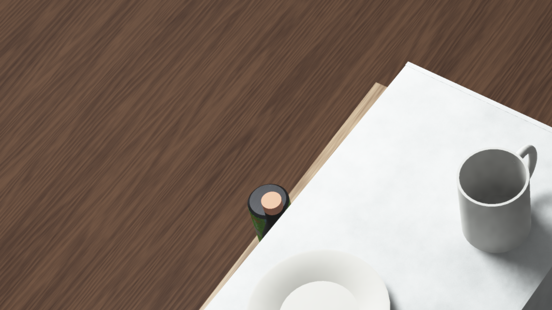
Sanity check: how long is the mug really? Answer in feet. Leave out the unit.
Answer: 0.4
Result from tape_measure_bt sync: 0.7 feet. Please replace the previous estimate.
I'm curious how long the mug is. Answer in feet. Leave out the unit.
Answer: 0.7
